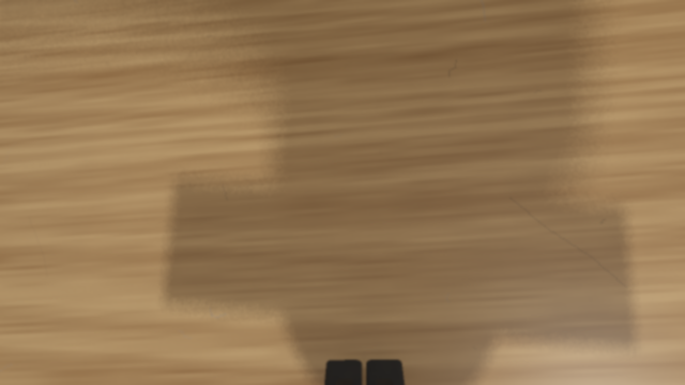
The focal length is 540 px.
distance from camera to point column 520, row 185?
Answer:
Roughly 5.7 inches
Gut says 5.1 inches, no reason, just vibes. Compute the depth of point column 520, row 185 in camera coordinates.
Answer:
Roughly 5.7 inches
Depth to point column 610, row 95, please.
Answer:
Roughly 5.9 inches
